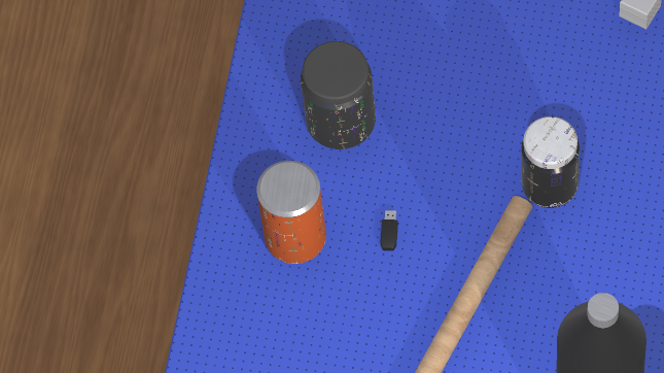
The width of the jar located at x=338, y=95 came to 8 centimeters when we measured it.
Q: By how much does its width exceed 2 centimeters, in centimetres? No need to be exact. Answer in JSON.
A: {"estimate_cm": 6}
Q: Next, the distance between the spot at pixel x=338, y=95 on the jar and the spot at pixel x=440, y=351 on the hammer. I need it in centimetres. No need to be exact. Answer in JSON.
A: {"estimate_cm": 31}
